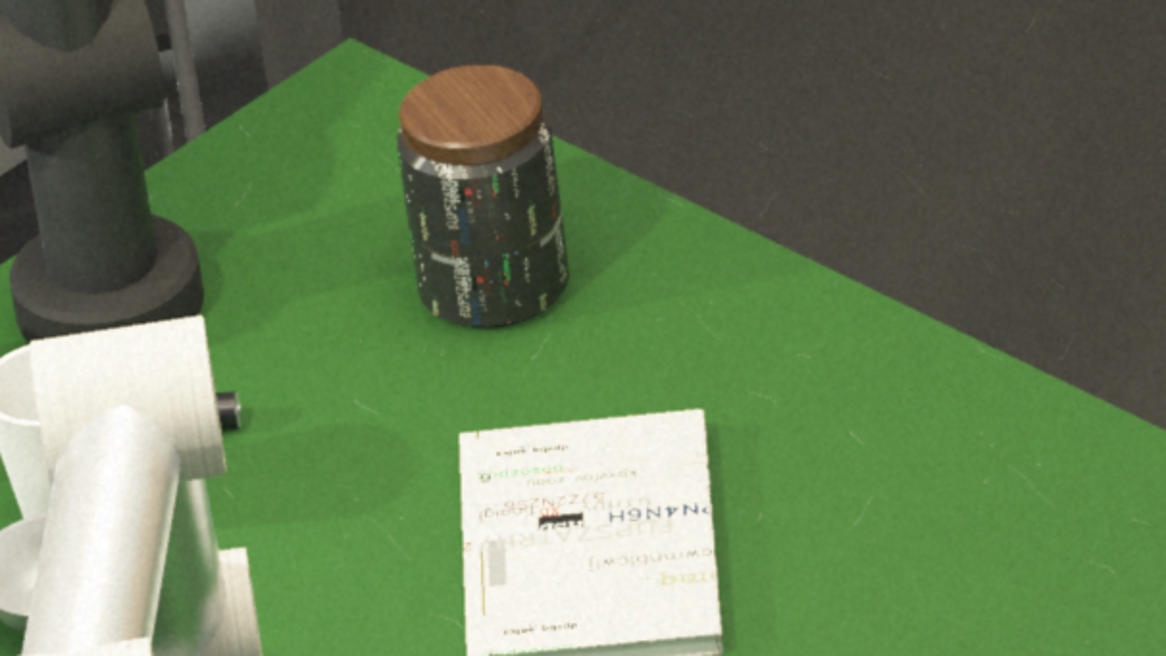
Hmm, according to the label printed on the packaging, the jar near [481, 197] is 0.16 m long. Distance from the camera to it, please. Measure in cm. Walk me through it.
True size = 16.0 cm (as stated)
Edge pixels: (463, 66), (500, 325)
Size in pixels = sqrt((500 - 463)^2 + (325 - 66)^2) = 262 px
Focal length ≈ 7130 px
Depth = focal length * true size / size in pixels = 7130 * 16.0 / 262 = 435.4 cm
